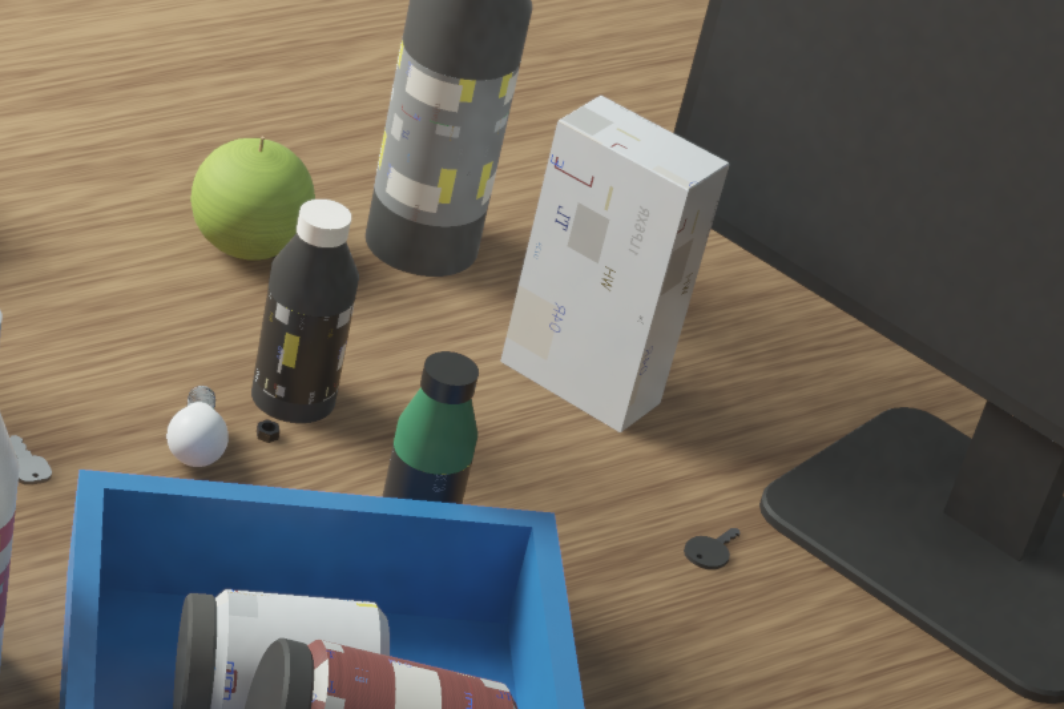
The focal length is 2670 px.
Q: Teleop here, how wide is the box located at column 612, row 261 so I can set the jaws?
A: around 0.1 meters
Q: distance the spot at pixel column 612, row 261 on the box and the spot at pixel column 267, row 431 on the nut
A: around 0.23 meters
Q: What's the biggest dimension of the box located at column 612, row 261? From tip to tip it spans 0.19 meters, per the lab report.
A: 0.19 meters
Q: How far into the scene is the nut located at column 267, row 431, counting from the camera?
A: around 1.63 meters
